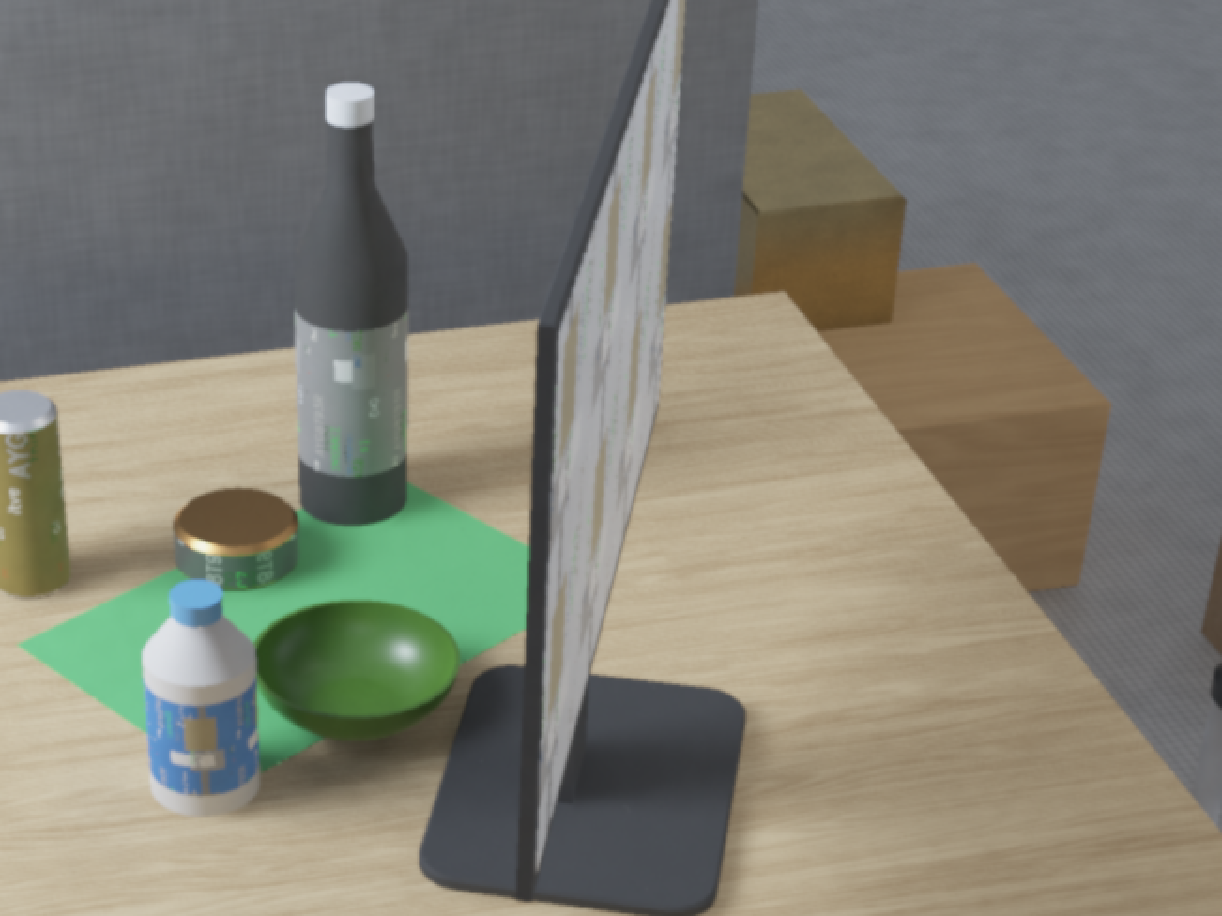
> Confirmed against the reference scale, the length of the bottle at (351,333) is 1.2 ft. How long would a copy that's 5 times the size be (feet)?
That comes to 6 ft.
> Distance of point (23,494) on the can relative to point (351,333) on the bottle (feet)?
It comes to 0.9 ft.
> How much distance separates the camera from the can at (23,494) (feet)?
Depth: 6.6 ft.
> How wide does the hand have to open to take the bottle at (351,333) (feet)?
0.3 ft
